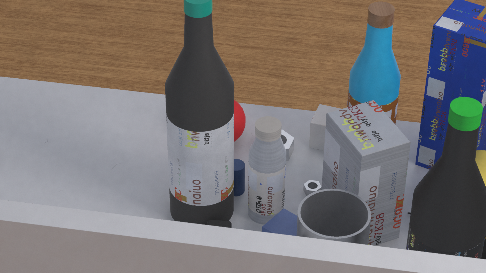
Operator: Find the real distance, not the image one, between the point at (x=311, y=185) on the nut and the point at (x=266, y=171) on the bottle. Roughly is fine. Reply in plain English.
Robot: Estimated: 12cm.
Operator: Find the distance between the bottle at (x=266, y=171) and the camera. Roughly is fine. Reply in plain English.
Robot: Roughly 138cm.
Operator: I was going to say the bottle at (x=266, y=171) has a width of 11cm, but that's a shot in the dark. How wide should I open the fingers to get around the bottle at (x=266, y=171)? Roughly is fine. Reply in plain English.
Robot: I'd say 4cm.
